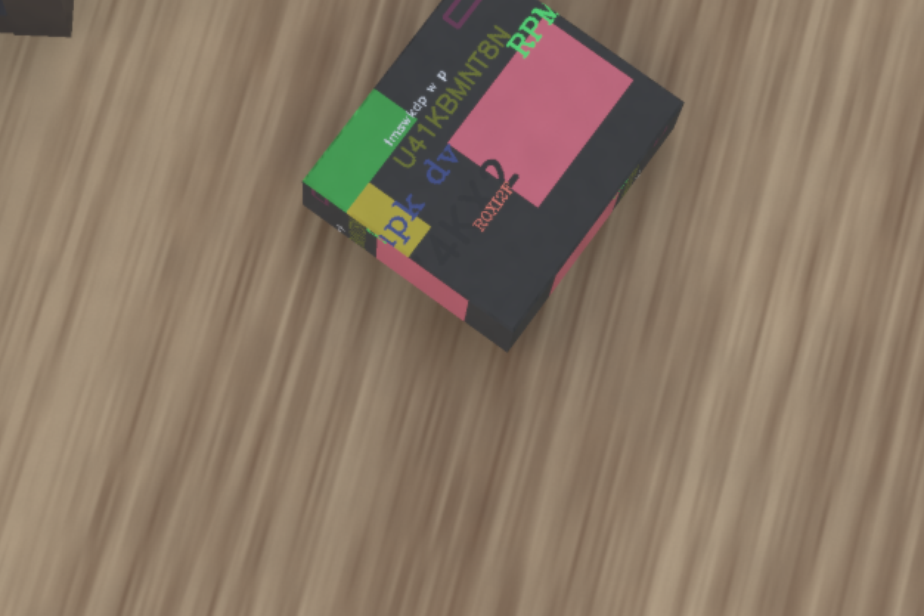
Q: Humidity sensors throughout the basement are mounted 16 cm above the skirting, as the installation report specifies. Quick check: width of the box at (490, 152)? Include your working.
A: Distance from the camera ≈ 80.7 cm
Edges: (385, 73), (596, 230)
Apparent size = sqrt((596 - 385)^2 + (230 - 73)^2) = 263 px
Focal length ≈ 2940 px
Physical size = distance from the camera * apparent size / focal length = 80.7 * 263 / 2940 = 7.2 cm
